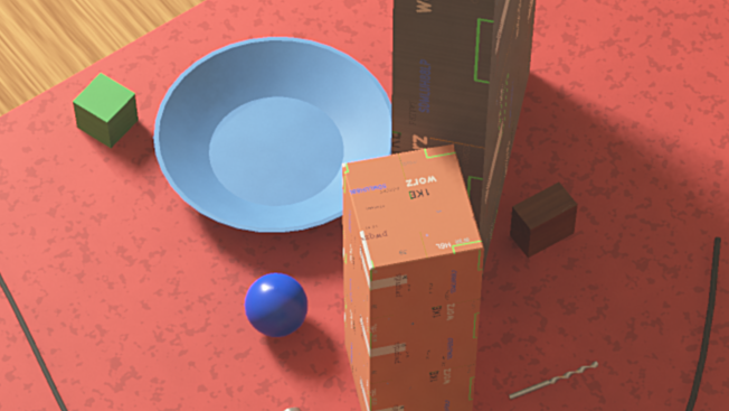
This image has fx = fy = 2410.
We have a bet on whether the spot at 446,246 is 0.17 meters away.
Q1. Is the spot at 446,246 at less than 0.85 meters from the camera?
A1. no

